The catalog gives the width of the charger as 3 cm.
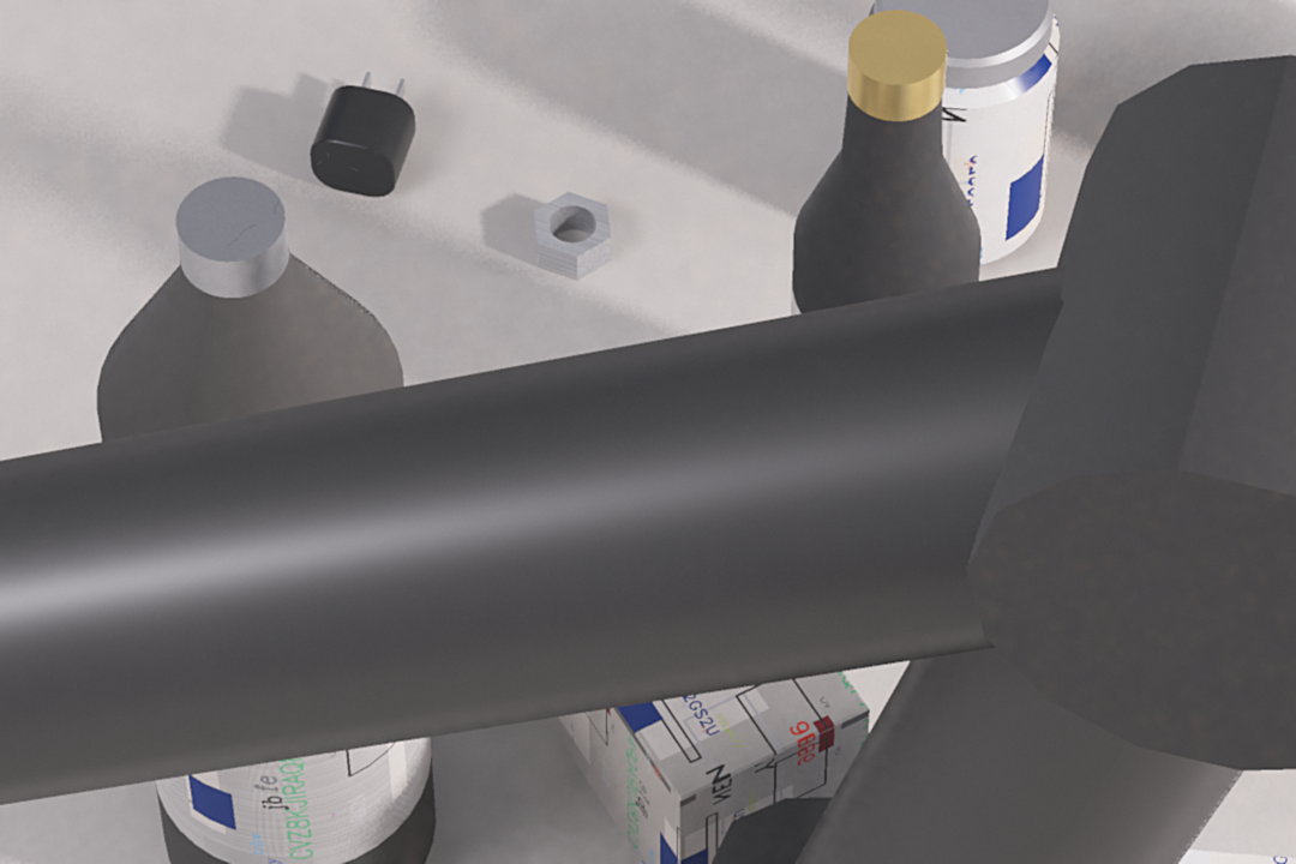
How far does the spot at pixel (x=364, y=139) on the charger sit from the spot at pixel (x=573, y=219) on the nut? 7 cm
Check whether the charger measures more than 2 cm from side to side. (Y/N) Y
